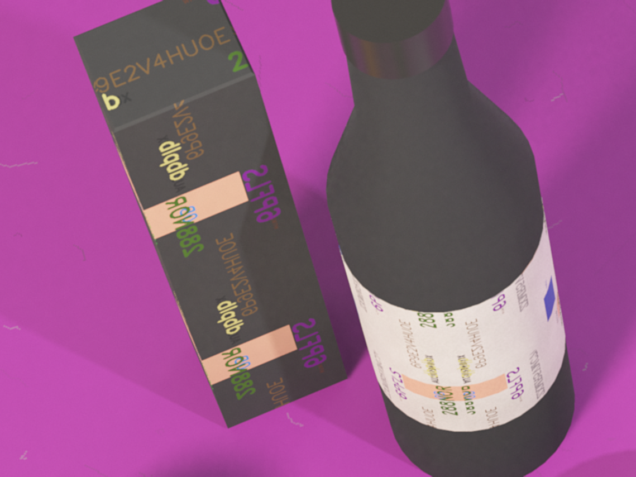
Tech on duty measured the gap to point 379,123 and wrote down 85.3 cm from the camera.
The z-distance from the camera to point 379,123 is 85.3 cm.
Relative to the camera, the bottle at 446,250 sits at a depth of 88.5 cm.
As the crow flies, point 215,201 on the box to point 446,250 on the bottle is 7.9 cm.
